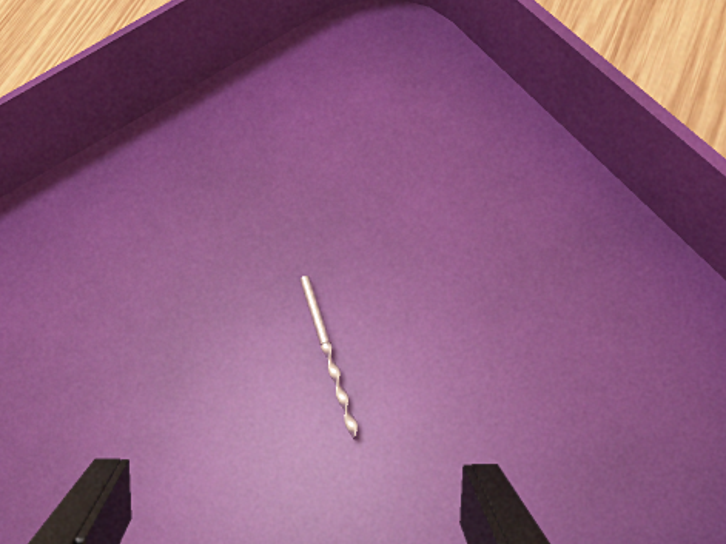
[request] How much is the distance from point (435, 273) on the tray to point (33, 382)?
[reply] about 147 mm
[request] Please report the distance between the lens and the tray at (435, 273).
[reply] about 247 mm
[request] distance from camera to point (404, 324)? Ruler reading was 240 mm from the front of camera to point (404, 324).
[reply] 240 mm
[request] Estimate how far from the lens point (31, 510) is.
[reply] about 230 mm
